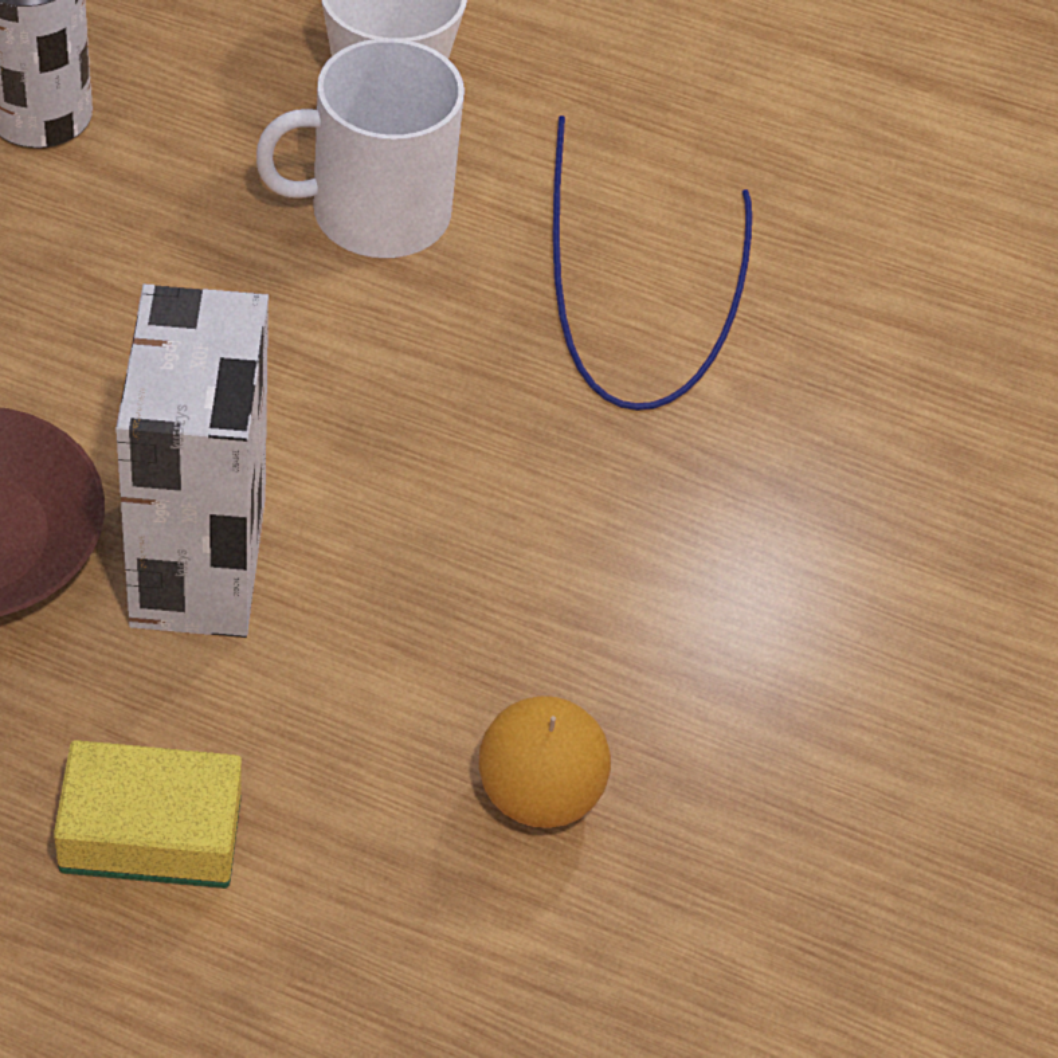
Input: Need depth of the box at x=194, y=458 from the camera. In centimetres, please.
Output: Somewhere near 110.4 cm.
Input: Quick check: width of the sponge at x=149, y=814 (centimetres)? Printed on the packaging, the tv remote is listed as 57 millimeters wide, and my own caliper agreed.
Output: Looks like 8.7 cm.
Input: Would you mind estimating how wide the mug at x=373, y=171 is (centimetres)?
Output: It's about 12.4 cm across.
